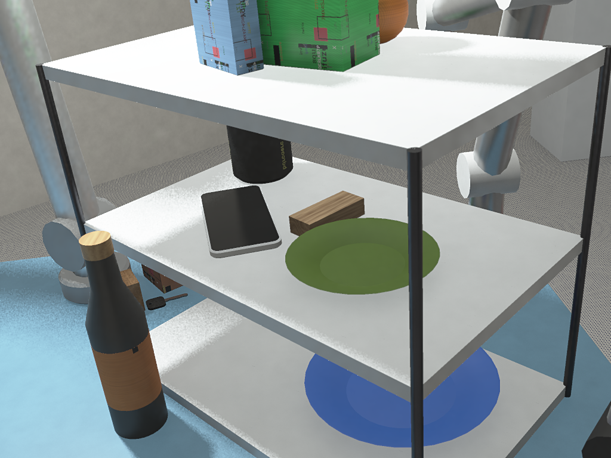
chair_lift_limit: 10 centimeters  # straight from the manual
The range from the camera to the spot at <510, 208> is 293 centimeters.
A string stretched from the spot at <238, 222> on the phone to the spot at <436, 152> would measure 34 centimeters.
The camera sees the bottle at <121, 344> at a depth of 68 centimeters.
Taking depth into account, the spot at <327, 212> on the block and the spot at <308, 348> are 19 centimeters apart.
